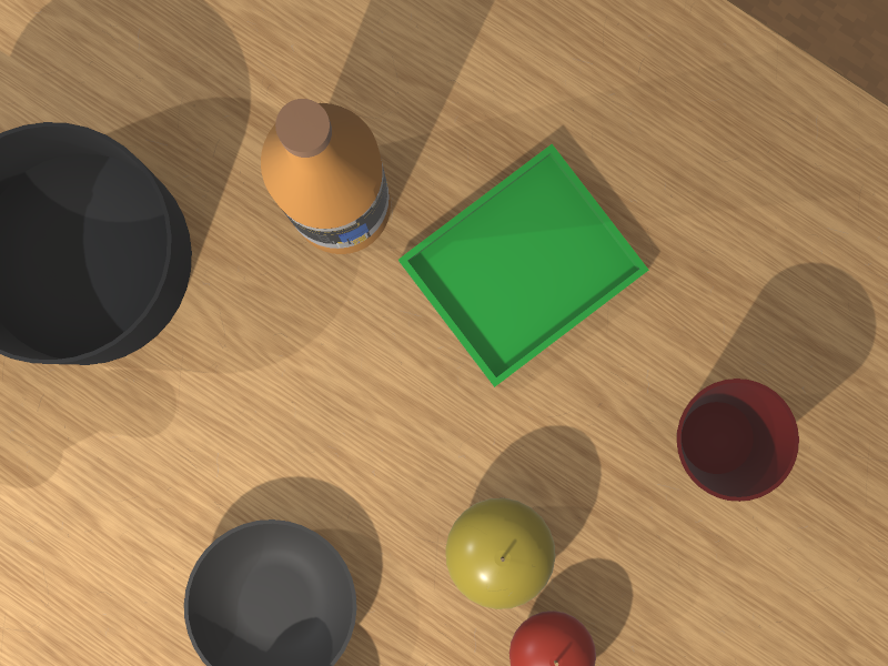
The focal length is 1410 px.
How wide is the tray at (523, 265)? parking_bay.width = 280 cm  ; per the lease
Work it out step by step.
Distance ≈ 106.8 cm
Edge pixels: (446, 323), (599, 206)
Size in the image = √((599 - 446)² + (323 - 206)²) = 193 px
True size = distance × size in the image / focal length = 106.8 × 193 / 1410 = 14.6 cm
